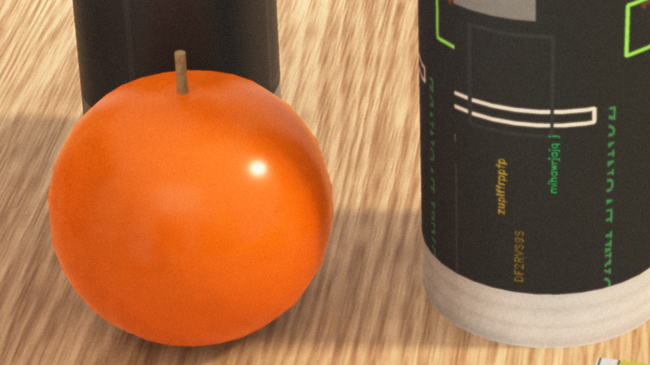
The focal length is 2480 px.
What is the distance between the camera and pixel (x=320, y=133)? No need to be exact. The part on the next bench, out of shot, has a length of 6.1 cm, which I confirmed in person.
The depth of pixel (x=320, y=133) is 67 cm.
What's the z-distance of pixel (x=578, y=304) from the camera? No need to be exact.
The camera is separated from pixel (x=578, y=304) by 57 cm.
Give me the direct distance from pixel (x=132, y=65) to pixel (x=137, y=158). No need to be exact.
The straight-line distance between pixel (x=132, y=65) and pixel (x=137, y=158) is 7 cm.
